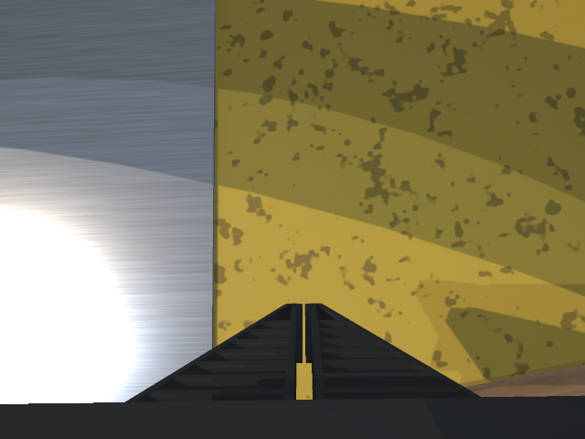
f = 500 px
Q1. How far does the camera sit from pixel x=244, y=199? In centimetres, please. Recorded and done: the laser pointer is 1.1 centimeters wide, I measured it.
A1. Roughly 21.2 centimeters.

